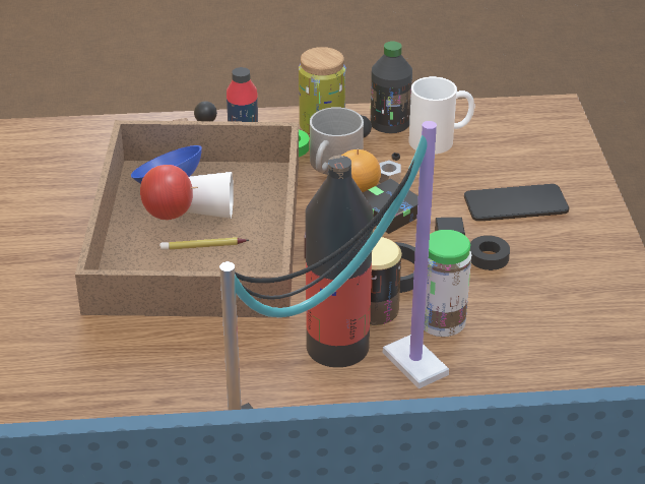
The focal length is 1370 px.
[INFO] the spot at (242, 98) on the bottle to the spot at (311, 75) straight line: 0.12m
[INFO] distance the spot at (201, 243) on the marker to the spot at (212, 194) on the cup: 0.08m
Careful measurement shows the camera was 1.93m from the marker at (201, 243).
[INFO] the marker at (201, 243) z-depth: 1.93m
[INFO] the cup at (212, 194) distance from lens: 1.95m
